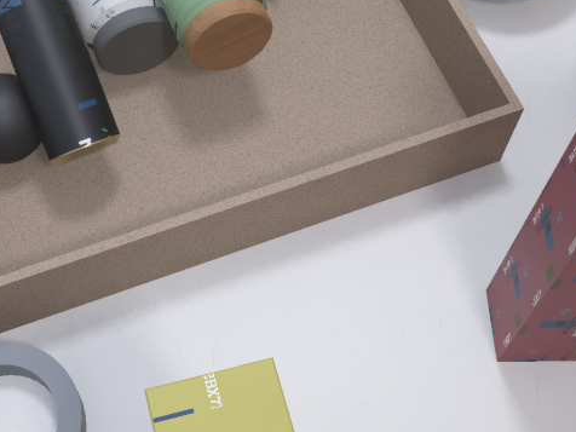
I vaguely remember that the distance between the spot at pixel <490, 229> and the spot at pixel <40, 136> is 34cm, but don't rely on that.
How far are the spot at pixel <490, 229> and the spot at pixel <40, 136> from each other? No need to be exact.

32cm

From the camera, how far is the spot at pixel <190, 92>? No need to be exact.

79cm

